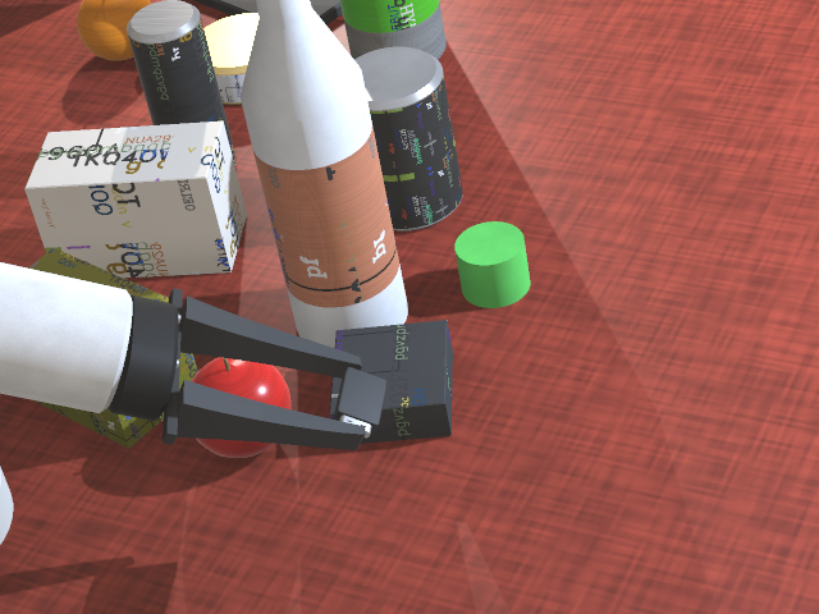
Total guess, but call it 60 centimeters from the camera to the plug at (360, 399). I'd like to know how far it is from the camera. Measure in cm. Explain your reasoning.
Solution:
True size ≈ 2.5 cm
Opposite edges: (338, 397), (382, 407)
Size in pixels = √((382 - 338)² + (407 - 397)²) = 45 px
Focal length ≈ 2020 px
Distance from the camera = focal length · true size / size in pixels = 2020 · 2.5 / 45 = 112.2 cm
